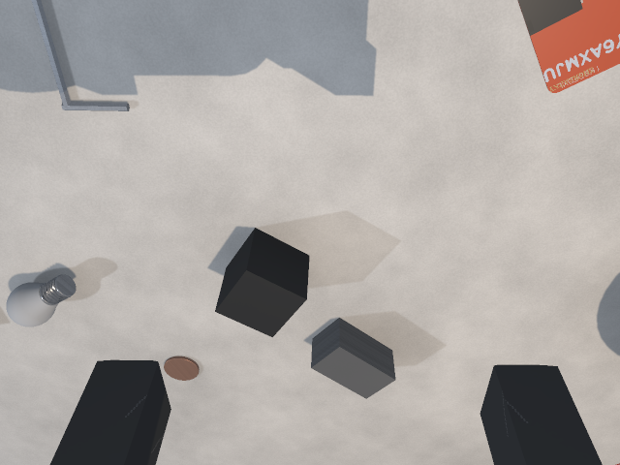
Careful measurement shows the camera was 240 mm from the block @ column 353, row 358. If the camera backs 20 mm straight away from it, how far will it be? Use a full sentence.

That would be 260 mm.

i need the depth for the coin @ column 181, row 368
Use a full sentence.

The distance between the lens and the coin @ column 181, row 368 is 275 mm.

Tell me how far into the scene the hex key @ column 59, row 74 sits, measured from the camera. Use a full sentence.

The distance between the lens and the hex key @ column 59, row 74 is 179 mm.

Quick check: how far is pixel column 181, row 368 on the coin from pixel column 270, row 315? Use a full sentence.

Going straight from pixel column 181, row 368 on the coin to pixel column 270, row 315 covers 90 mm.

